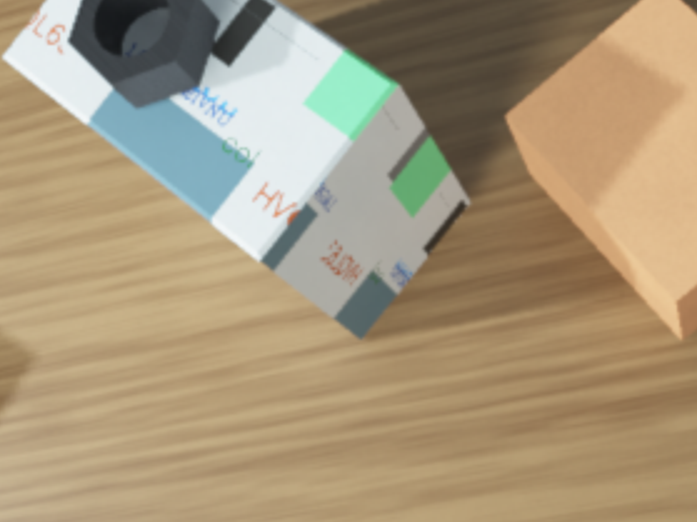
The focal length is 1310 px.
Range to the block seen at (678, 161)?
Estimated at 21.5 centimetres.
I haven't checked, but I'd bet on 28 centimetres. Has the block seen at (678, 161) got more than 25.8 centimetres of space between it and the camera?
no
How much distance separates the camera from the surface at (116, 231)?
I'd estimate 27.5 centimetres.
